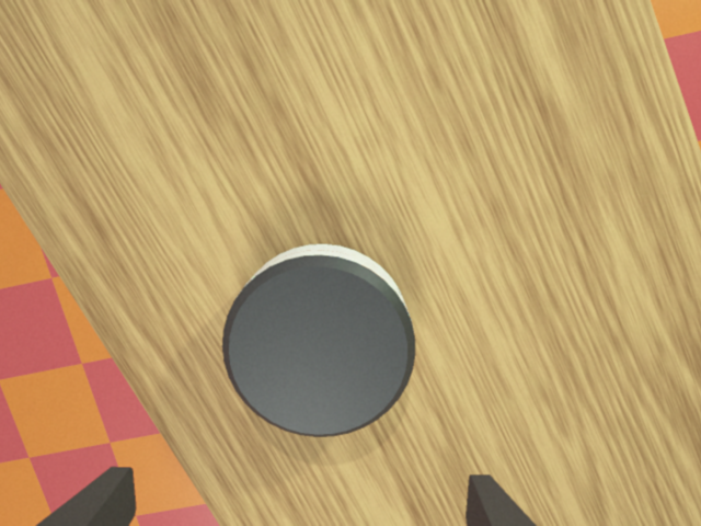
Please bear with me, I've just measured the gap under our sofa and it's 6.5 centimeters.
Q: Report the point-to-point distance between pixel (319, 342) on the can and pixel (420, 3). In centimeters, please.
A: 15.3
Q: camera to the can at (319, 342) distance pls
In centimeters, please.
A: 19.6
